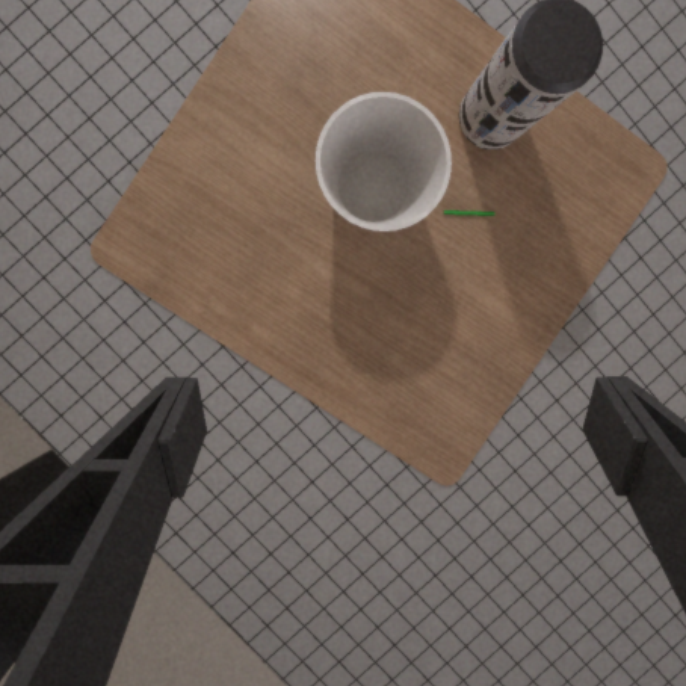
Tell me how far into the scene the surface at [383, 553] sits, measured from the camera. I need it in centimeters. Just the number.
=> 46.6
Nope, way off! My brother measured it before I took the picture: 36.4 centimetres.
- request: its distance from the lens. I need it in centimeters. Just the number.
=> 36.4
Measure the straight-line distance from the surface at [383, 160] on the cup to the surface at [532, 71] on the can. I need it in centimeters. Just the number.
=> 11.6
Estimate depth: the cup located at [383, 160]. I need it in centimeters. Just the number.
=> 33.5
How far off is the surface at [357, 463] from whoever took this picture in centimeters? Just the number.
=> 35.8
